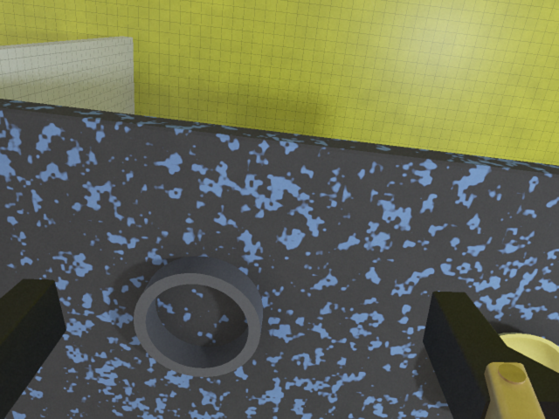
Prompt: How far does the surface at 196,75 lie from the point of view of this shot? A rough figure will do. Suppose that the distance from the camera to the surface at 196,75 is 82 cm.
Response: 82 cm from the camera.

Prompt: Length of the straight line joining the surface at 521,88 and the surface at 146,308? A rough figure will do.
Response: It comes to 79 cm.

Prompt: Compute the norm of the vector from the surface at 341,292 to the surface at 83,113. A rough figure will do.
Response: It comes to 21 cm.

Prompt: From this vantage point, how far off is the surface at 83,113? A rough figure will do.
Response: 28 cm.

